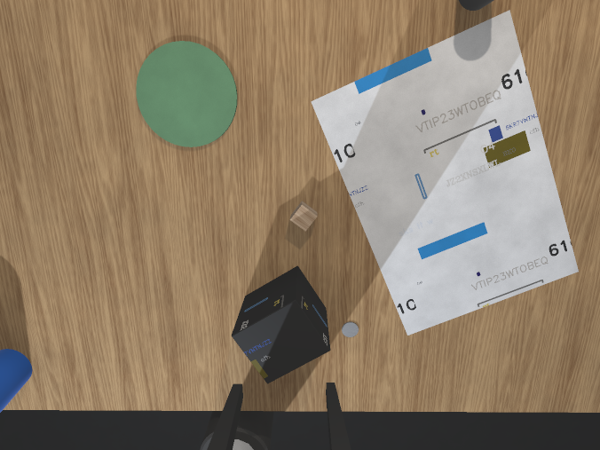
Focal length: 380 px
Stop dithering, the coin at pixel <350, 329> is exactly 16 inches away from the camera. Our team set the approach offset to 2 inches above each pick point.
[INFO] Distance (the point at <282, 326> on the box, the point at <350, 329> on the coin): 4 inches
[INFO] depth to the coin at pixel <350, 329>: 16 inches
